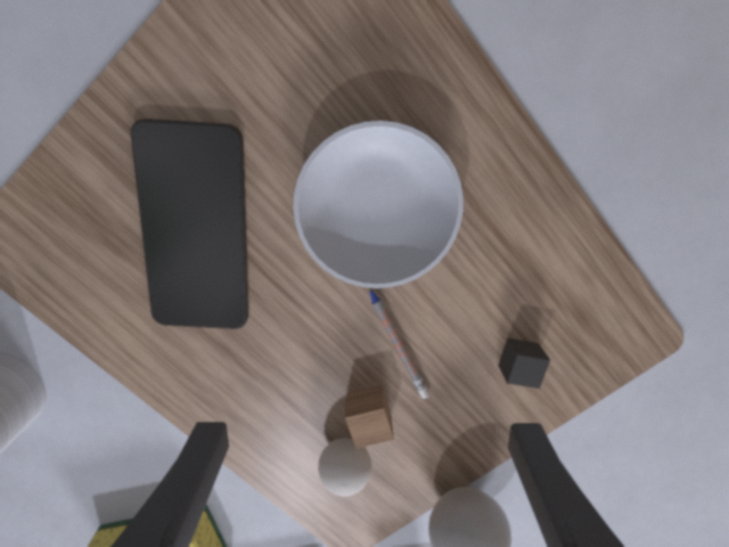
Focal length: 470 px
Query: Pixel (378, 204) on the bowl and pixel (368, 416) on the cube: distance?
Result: Approx. 15.5 cm
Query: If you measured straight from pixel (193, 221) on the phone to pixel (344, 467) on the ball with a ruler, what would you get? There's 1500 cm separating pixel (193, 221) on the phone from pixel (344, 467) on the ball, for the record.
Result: 1500 cm can't be right. It looks like about 21 cm.
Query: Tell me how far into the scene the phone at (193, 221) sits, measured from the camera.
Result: Approx. 31.1 cm
